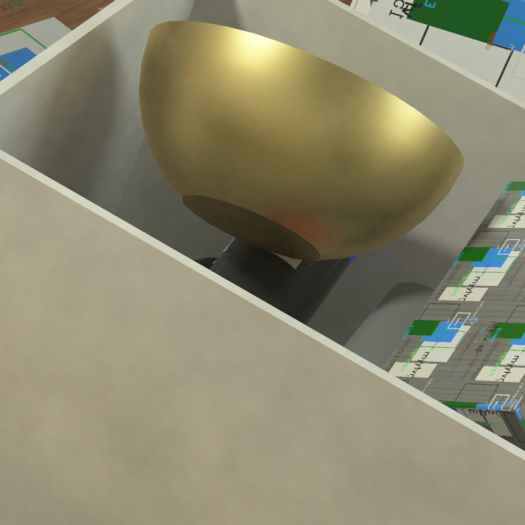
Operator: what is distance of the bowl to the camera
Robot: Approximately 1.29 metres
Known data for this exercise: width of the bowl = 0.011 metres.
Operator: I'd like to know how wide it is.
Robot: About 0.16 metres, going by the photo. Is 0.011 metres a typo?
